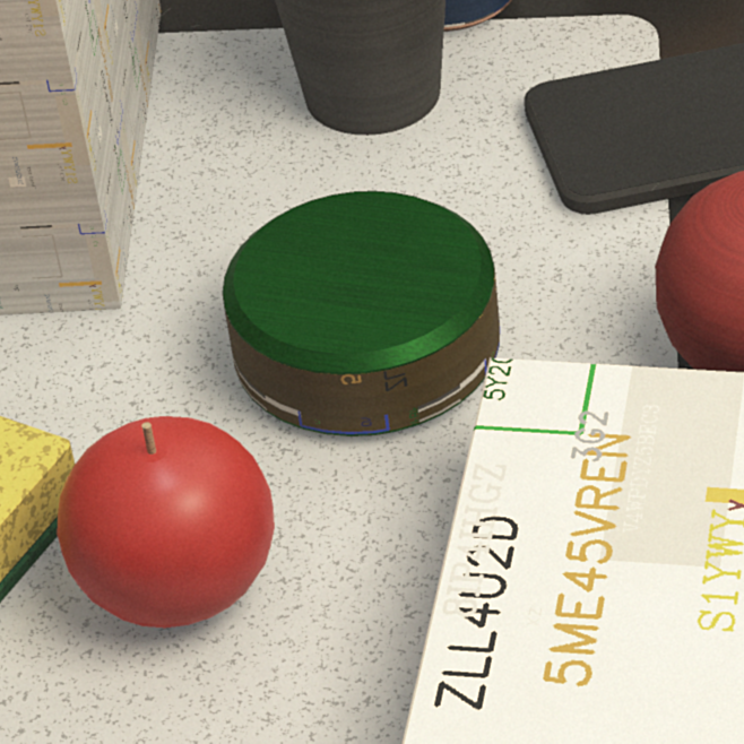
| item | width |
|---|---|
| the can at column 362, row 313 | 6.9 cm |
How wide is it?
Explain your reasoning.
Real size = 6.9 cm (given)
No estimate is needed, so the answer is 6.9 cm.
